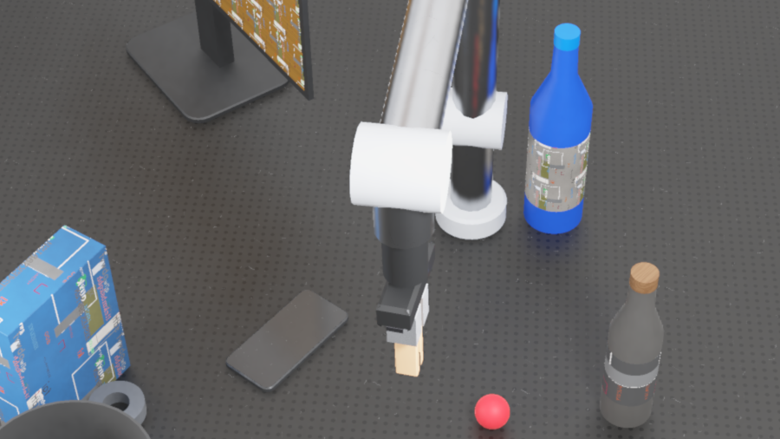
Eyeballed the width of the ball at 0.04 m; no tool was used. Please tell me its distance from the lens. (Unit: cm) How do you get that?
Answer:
Real span: about 3.8 cm
Edge pixels: (475, 412), (509, 412)
Span in pixels = 509 - 475 = 34 px
Focal length: about 1590 px
Distance from the camera = focal length * real span / span in pixels = 1590 * 3.8 / 34 = 177.7 cm
